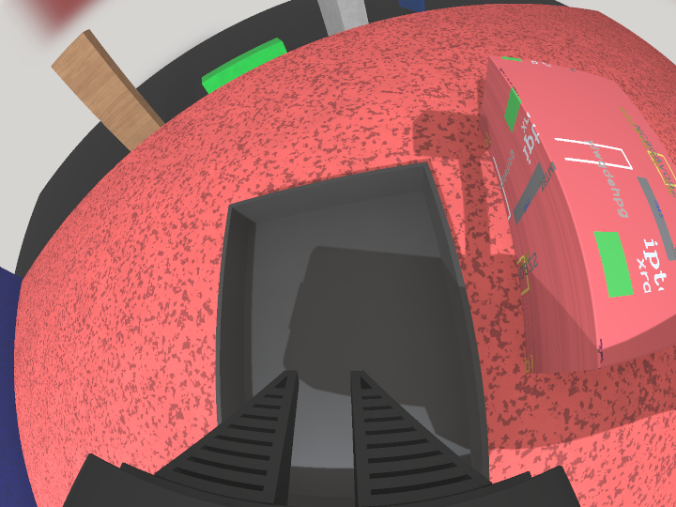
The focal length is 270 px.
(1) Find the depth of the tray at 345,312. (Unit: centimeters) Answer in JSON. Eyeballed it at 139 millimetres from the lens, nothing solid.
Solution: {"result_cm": 15.6}
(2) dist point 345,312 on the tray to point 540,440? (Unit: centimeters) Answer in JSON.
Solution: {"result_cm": 14.4}
